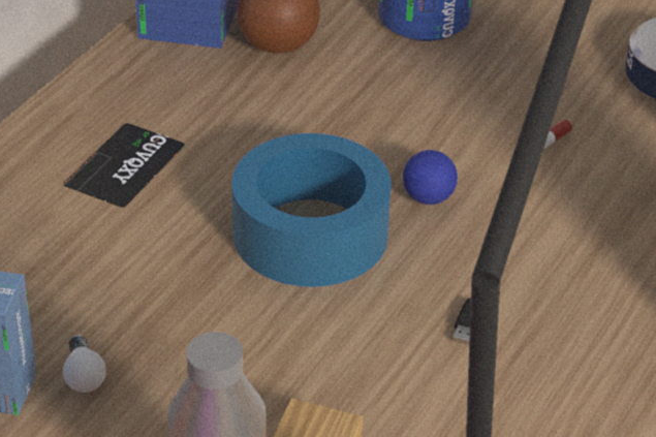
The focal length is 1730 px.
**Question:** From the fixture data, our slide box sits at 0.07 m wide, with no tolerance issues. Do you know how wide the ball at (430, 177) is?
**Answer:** Measured across, the ball at (430, 177) comes to 0.04 m.

